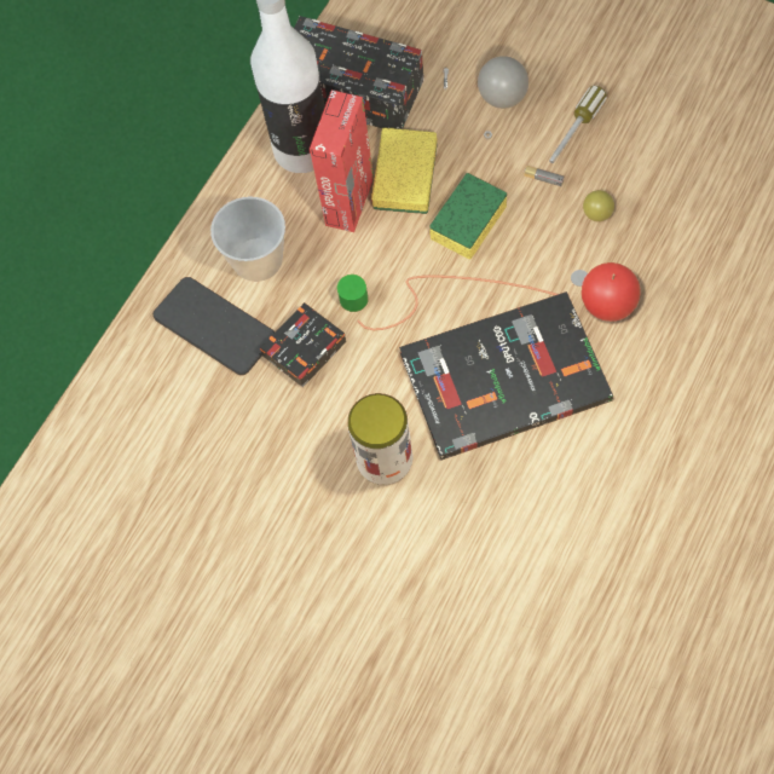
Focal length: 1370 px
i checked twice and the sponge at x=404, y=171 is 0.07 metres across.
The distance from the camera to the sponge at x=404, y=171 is 1.71 metres.
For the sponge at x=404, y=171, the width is 0.07 metres.
